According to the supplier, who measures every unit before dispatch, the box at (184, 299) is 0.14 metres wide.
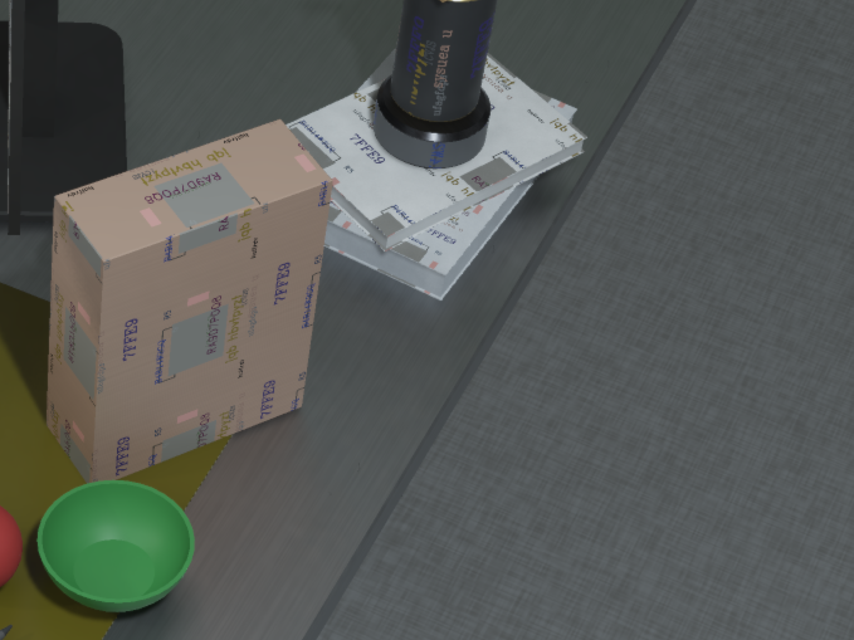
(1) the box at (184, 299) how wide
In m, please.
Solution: Using the given value, 0.14 metres.
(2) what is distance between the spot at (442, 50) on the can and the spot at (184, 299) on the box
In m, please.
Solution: Straight line: 0.24 metres.
